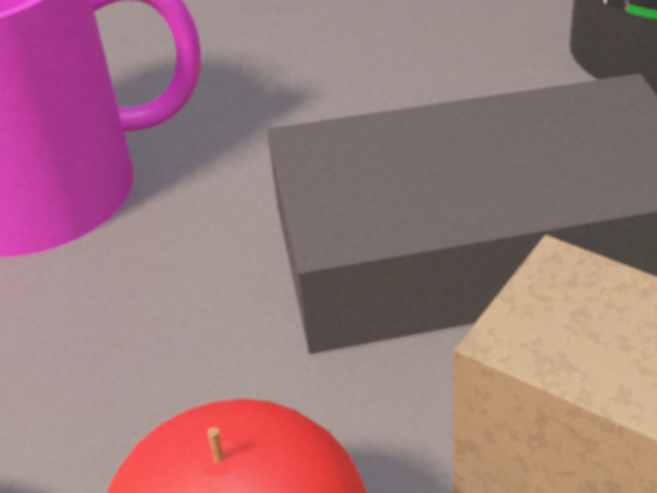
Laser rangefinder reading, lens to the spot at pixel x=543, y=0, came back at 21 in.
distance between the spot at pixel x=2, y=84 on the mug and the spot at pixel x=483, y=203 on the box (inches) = 7
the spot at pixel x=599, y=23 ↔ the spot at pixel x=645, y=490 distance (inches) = 10
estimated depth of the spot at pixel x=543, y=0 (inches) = 21
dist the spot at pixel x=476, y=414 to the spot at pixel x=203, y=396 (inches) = 4
